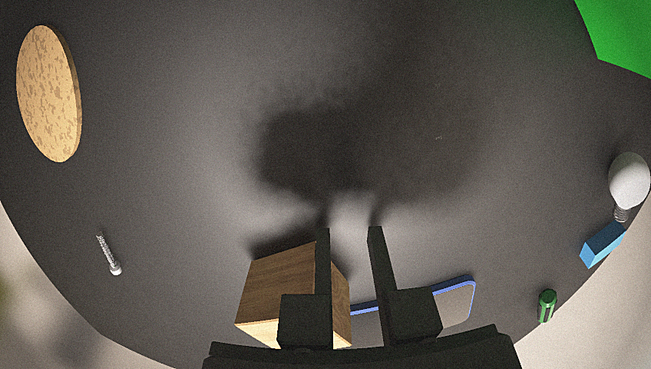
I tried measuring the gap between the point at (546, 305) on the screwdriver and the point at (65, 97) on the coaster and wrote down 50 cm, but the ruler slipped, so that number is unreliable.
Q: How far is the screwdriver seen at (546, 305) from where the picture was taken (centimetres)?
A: 15.9 cm.
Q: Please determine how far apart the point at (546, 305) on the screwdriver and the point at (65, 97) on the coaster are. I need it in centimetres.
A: 40.3 cm.
